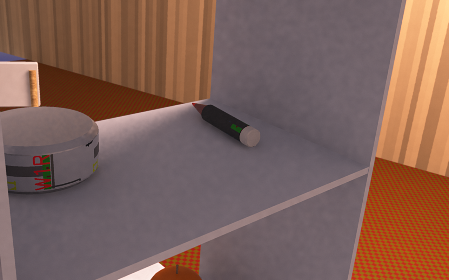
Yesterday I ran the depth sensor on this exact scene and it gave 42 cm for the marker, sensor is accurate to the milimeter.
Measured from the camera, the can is 31 cm away.
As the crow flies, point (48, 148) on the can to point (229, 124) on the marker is 15.4 cm.
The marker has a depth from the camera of 42 cm.
